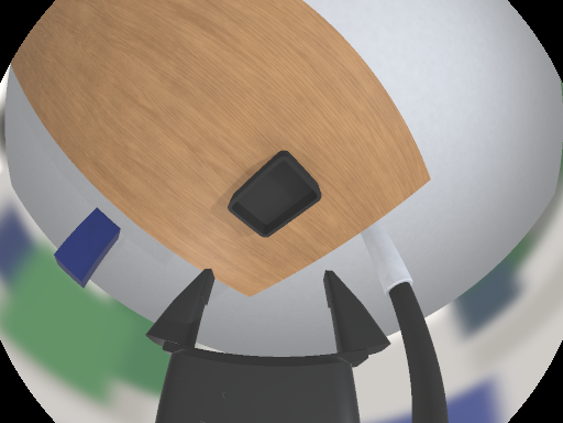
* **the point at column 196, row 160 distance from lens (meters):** 0.271
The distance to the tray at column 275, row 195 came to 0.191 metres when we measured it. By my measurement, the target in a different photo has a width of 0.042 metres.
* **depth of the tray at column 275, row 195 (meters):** 0.191
